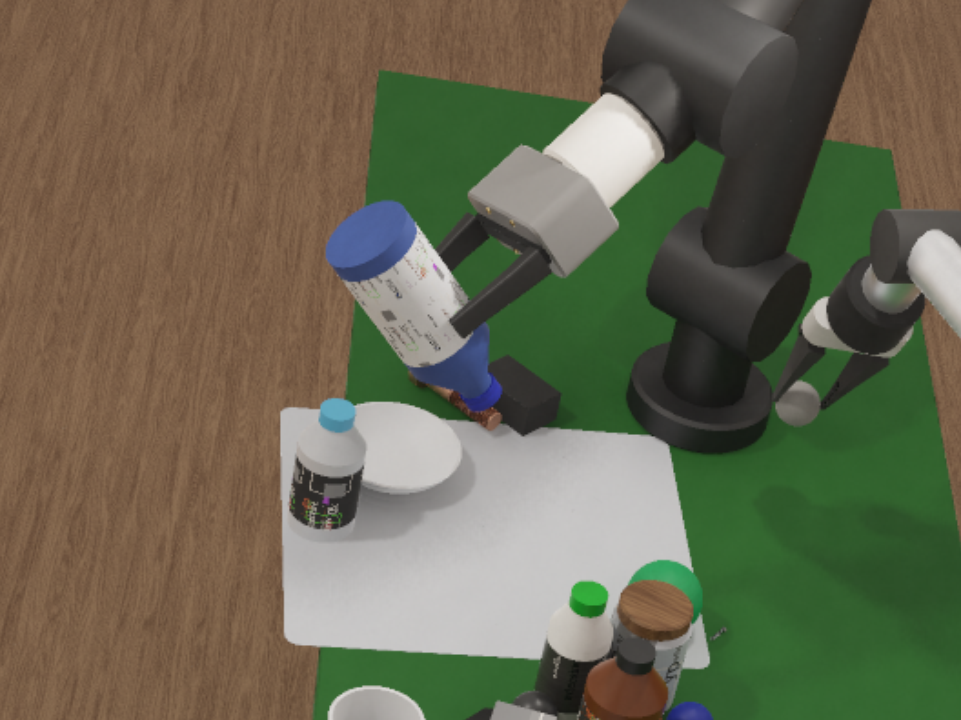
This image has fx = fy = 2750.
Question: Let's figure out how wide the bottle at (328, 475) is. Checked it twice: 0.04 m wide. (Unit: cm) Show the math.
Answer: Physical size: about 4.0 cm (given)
There's nothing to calculate: the width is 4.0 cm.
